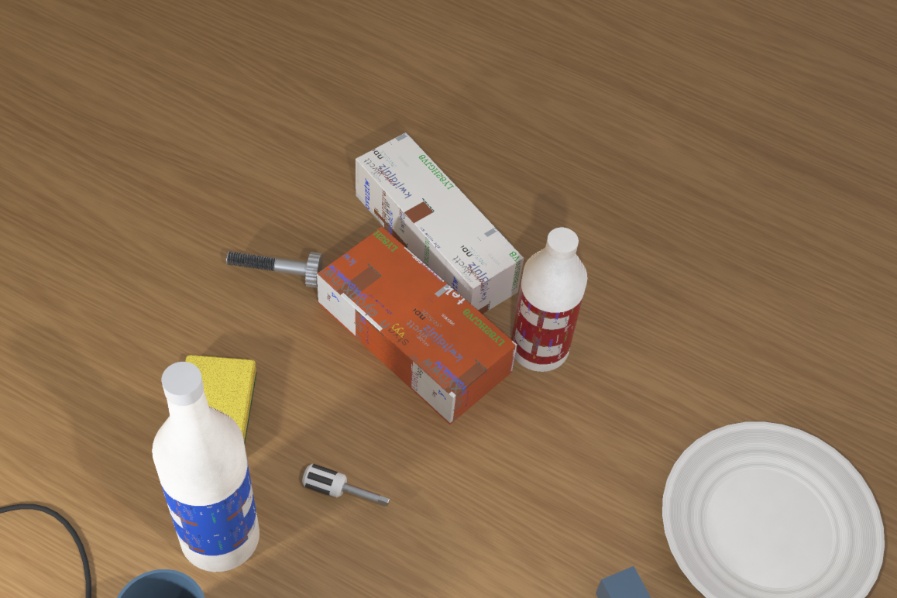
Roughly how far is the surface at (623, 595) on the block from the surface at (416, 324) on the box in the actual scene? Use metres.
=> 0.346 metres
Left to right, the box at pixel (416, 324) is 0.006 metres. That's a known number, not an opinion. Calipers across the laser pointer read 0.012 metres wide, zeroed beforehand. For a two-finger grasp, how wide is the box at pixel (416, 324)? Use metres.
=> Roughly 0.106 metres. The 0.006 metres figure must have the wrong number or unit.
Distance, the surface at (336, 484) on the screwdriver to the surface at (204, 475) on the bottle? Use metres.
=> 0.215 metres
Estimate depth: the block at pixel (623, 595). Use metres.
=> 1.189 metres
